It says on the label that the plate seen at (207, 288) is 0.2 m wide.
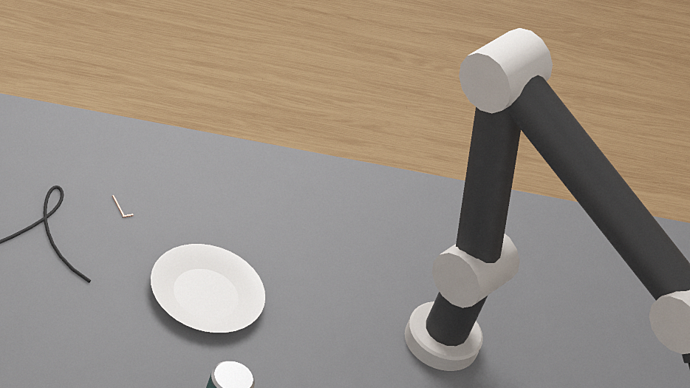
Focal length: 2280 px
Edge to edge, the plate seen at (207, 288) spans 0.2 m.
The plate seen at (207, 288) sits 3.9 m from the camera.
